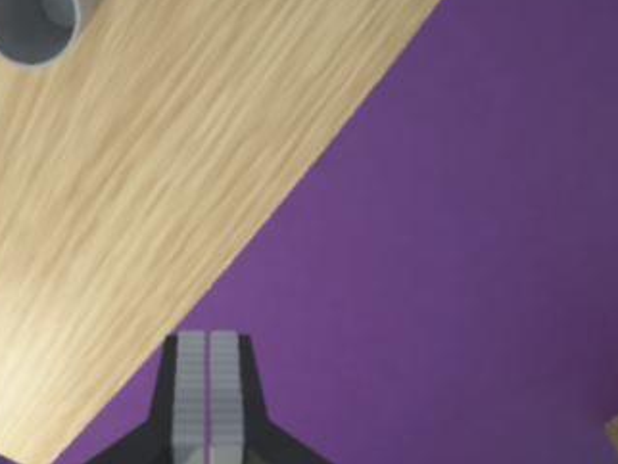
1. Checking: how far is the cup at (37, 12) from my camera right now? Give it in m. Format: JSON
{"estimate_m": 0.34}
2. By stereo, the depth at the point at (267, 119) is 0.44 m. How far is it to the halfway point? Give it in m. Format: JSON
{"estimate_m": 0.22}
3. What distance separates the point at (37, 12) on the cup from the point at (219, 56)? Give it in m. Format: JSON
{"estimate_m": 0.16}
